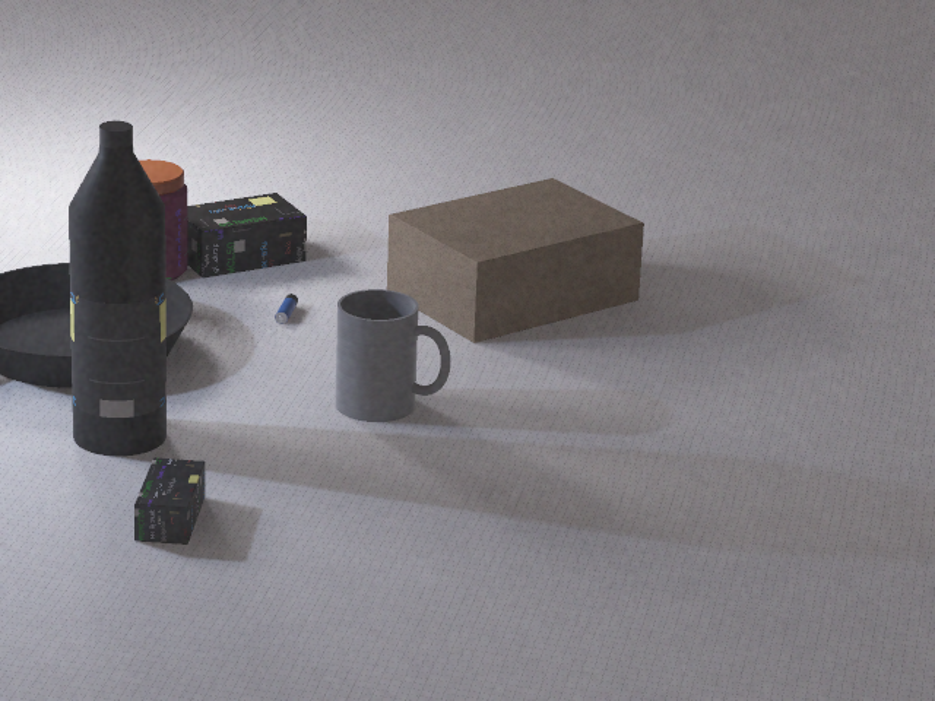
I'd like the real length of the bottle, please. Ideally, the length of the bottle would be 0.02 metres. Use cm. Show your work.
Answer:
Depth: about 248.6 cm
Endpoints: (114, 121), (120, 456)
Apparent size = sqrt((120 - 114)^2 + (456 - 121)^2) = 335 px
Focal length: about 2710 px
True size = depth * apparent size / focal length = 248.6 * 335 / 2710 = 30.7 cm
